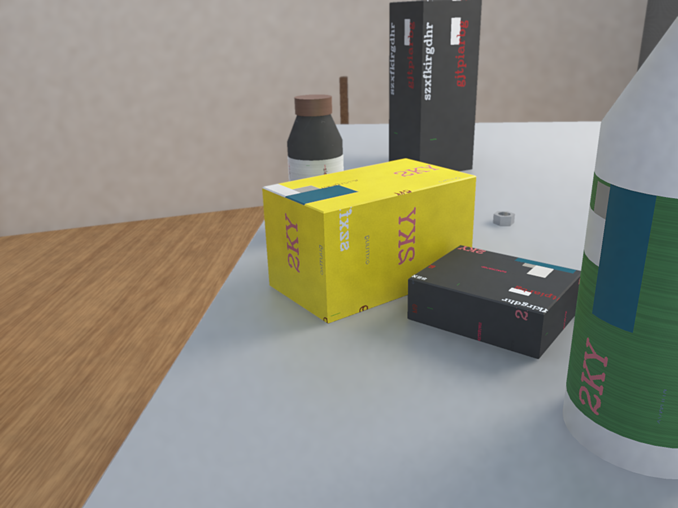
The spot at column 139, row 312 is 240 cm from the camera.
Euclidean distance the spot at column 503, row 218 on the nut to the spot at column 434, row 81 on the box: 23.5 cm
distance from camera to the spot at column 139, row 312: 240 cm
